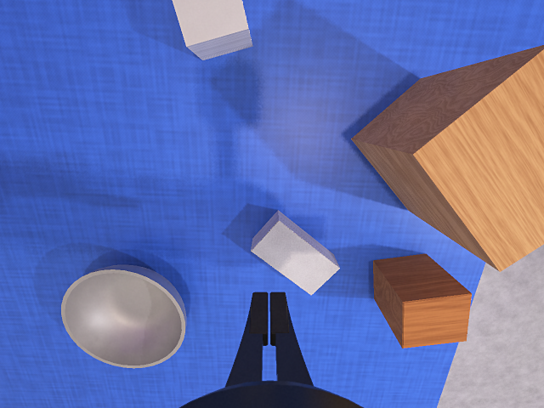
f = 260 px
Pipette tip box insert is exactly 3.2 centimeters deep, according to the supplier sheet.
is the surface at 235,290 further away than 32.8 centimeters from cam No
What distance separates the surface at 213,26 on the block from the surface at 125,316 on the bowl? 24.6 centimeters
